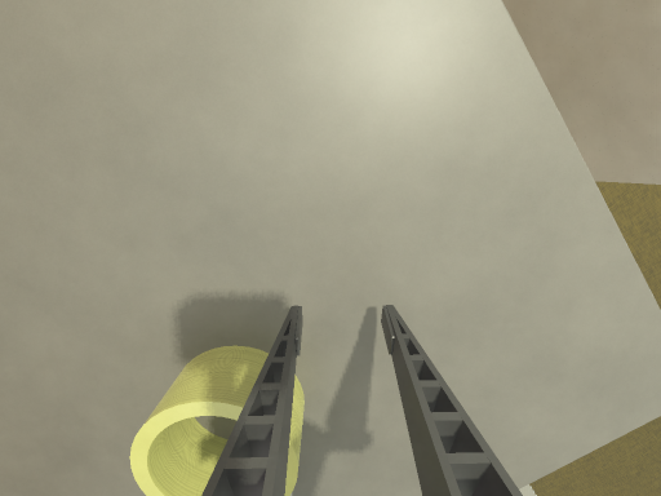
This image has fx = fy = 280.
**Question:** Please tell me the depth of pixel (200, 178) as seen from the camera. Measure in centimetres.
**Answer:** 16.3

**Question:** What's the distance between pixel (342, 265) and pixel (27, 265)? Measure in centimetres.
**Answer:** 19.7

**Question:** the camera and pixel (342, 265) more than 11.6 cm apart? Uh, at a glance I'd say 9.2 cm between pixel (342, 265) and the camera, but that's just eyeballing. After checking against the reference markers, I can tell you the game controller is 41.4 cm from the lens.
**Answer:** yes

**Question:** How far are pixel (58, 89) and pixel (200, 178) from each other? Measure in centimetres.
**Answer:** 8.3

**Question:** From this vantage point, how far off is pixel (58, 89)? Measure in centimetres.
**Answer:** 14.9

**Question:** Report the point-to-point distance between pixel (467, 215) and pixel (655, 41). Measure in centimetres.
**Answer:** 35.8

